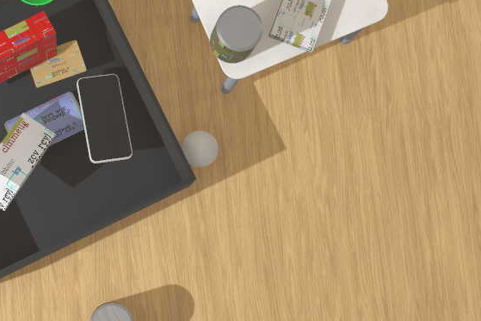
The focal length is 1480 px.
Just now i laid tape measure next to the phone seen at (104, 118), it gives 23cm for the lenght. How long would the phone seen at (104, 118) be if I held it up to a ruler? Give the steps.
True size ≈ 23.0 cm (as stated)
There's nothing to calculate: the length is 23.0 cm.
